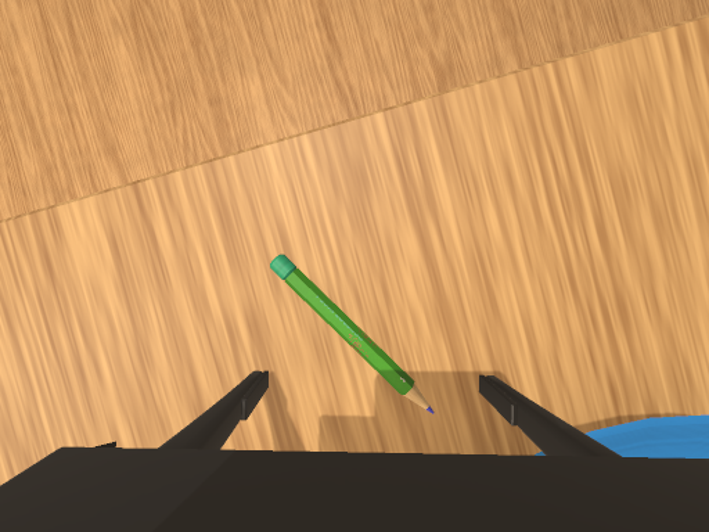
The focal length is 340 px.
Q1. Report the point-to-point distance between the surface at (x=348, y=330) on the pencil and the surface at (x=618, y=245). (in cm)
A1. 11.5 cm

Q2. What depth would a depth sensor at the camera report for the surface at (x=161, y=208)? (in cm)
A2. 14.6 cm

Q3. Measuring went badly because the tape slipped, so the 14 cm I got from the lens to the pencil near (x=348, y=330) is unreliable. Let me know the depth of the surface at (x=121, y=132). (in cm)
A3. 81.5 cm

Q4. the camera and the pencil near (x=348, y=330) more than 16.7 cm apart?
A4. No

